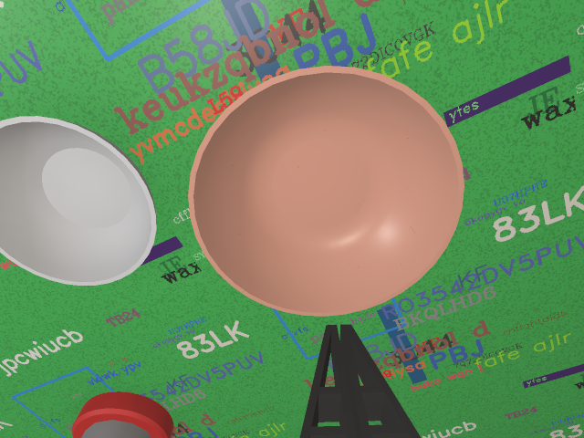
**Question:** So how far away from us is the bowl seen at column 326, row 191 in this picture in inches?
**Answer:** 9.6 in

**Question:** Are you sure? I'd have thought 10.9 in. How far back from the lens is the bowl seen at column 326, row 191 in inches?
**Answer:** 9.6 in

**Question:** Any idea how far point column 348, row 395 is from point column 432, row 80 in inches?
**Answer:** 7.8 in

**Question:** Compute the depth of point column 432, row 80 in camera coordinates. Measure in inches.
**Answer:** 8.5 in

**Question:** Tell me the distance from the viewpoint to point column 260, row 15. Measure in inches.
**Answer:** 7.9 in

